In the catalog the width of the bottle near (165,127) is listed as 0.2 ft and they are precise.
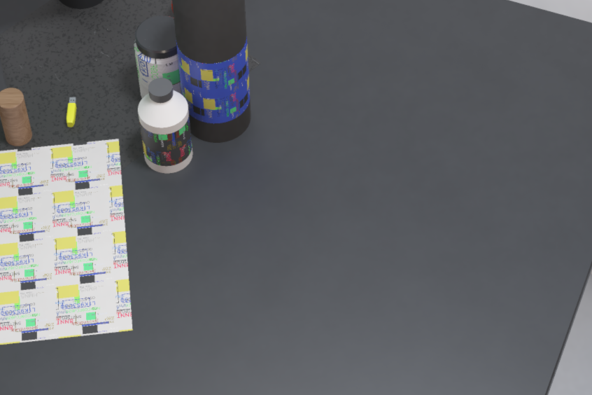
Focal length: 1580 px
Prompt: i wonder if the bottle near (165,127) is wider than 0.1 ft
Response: yep

